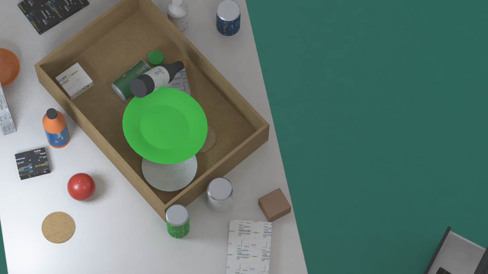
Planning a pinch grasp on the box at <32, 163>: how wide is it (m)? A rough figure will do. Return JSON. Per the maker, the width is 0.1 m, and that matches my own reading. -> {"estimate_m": 0.1}
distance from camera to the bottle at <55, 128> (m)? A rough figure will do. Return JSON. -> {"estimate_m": 4.4}
